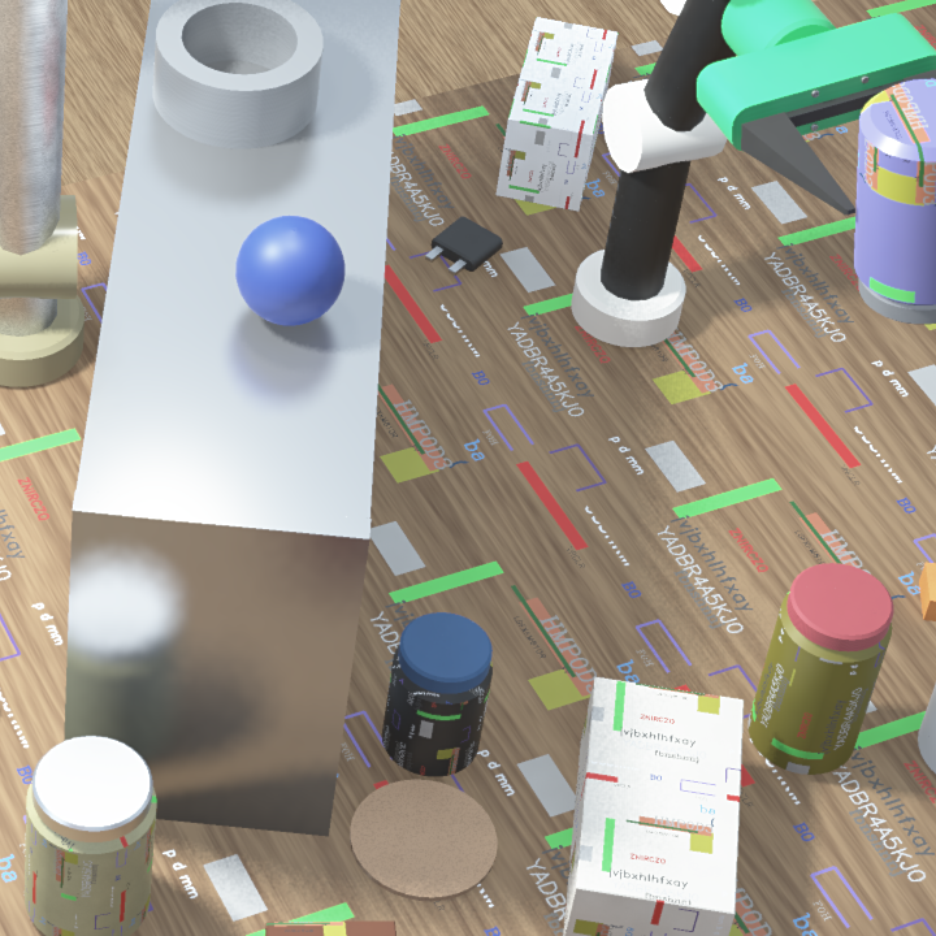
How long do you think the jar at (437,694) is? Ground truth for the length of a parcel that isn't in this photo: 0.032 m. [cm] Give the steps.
Distance ~ 195.7 cm
Endpoints: (424, 775), (451, 614)
Span in pixels = sqrt((451 - 424)**2 + (775 - 614)**2) = 163 px
Focal length ~ 3050 px
Actual span = distance * span in pixels / focal length = 195.7 * 163 / 3050 = 10.5 cm
